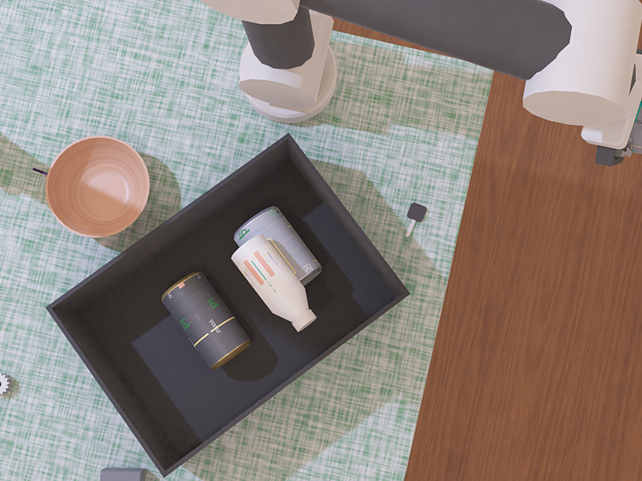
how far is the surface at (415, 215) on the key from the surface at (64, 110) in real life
Around 528mm.
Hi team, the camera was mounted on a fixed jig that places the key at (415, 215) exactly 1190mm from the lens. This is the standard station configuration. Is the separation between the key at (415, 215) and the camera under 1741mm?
yep
